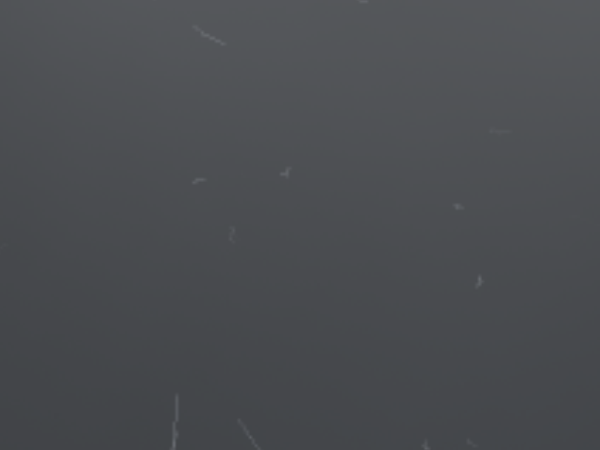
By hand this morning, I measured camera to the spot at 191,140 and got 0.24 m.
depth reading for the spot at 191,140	0.24 m.
